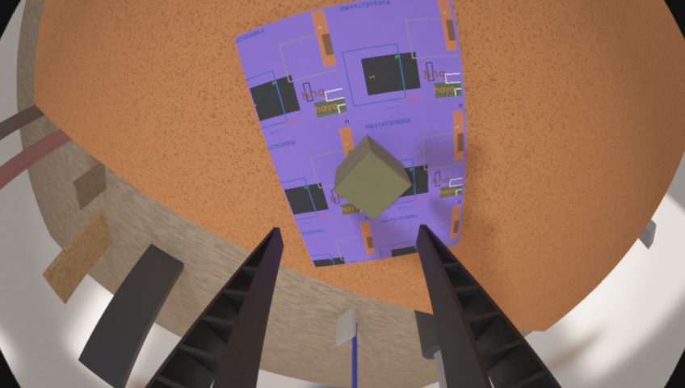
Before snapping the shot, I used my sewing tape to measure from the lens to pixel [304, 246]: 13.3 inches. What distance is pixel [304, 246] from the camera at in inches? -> 13.3 inches, going by the figure you gave.
